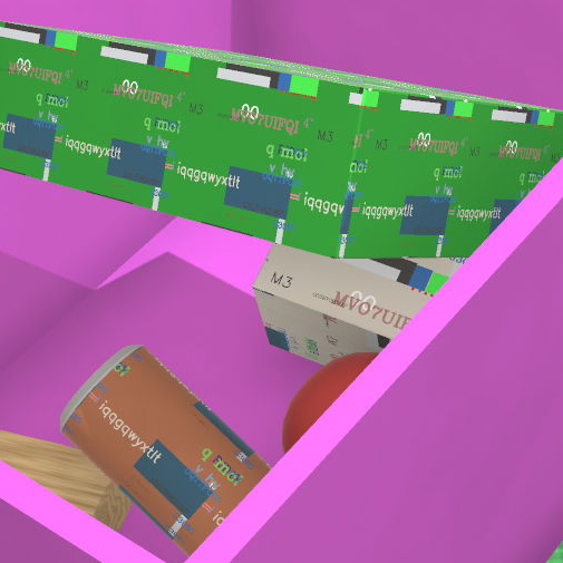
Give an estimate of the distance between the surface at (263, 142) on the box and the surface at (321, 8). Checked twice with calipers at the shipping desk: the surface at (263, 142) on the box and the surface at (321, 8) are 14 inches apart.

14 inches

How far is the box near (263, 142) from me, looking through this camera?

about 29.4 inches

